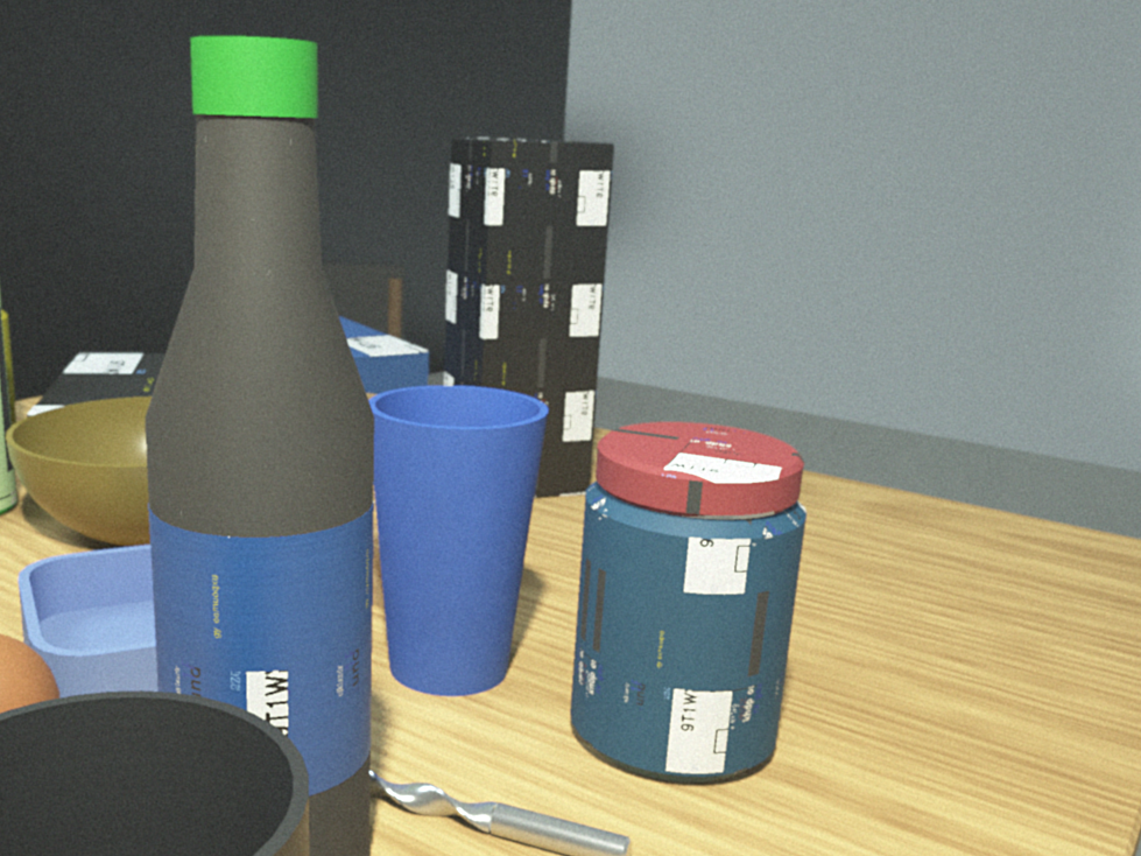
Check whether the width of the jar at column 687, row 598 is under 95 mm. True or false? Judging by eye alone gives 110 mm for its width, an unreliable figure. true
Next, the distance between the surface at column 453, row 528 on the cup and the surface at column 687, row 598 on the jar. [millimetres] The distance is about 93 mm.
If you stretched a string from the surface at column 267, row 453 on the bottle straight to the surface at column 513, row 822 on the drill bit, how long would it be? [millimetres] roughly 151 mm
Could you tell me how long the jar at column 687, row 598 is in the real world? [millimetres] 124 mm.
